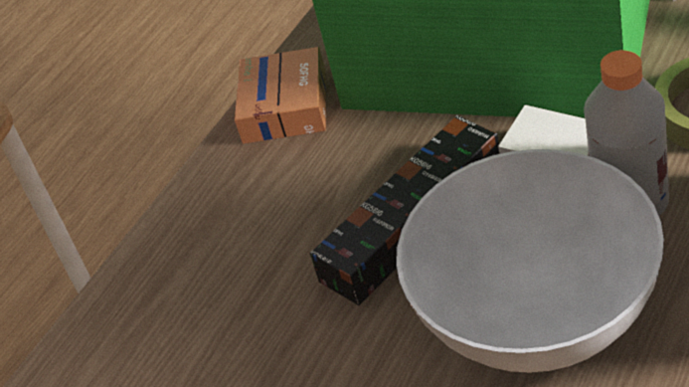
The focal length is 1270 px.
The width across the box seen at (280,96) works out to 79 mm.
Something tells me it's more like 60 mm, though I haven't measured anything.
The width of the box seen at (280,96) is 79 mm.
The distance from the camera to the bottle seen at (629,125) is 929 mm.
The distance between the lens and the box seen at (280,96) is 1123 mm.
